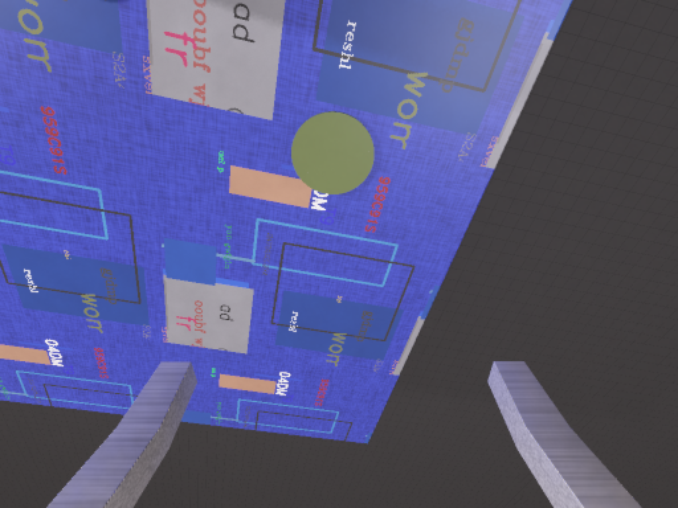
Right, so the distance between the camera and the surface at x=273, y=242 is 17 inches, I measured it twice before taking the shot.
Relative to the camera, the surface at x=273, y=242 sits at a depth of 17 inches.
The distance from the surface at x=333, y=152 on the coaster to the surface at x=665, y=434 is 100 inches.
